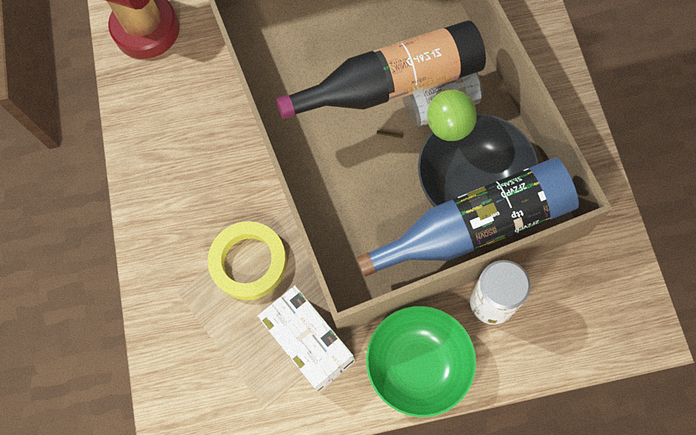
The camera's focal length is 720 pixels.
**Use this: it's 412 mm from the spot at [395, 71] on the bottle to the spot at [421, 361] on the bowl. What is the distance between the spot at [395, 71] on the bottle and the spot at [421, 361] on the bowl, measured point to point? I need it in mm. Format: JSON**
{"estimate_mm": 412}

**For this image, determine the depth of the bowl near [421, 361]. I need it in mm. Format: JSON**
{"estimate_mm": 1023}

